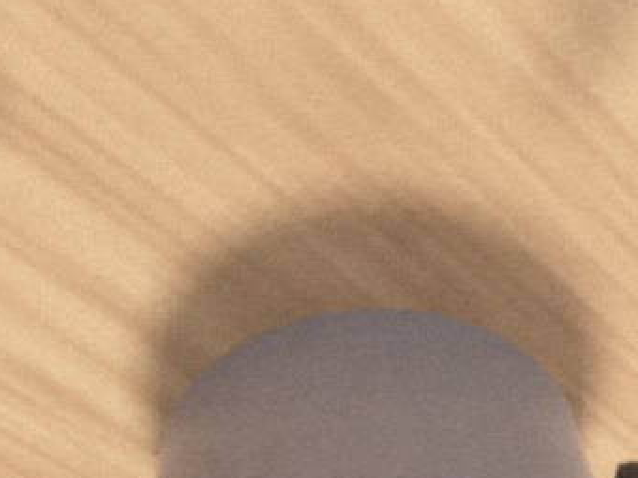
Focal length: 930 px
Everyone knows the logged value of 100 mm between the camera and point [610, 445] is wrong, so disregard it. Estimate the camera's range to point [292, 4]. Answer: It's about 156 mm away.
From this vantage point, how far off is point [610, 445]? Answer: 216 mm.
